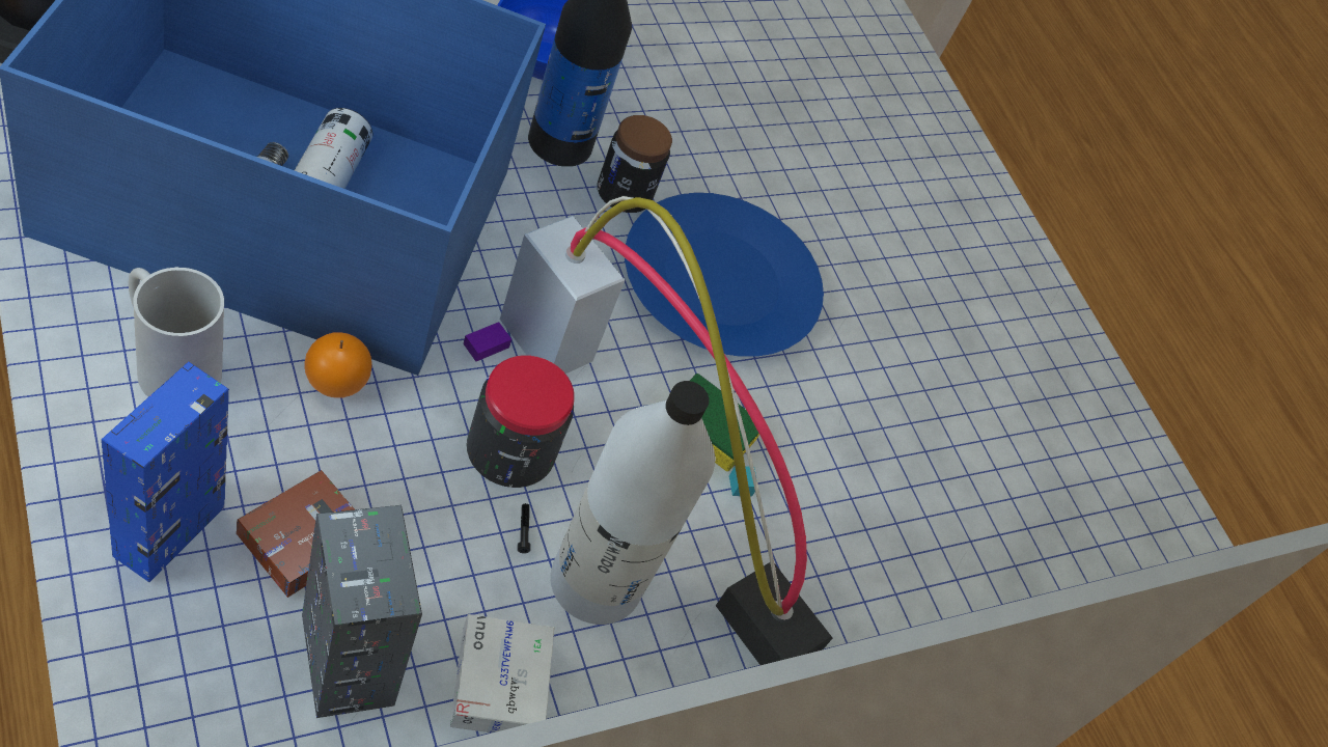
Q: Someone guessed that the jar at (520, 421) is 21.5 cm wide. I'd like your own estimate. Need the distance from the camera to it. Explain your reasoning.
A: Real span ≈ 8.4 cm
Edges: (476, 406), (564, 436)
Span in pixels = √((564 − 476)² + (436 − 406)²) = 93 px
Focal length ≈ 1390 px
Depth = focal length × real span ÷ span in pixels = 1390 × 8.4 ÷ 93 = 125.5 cm
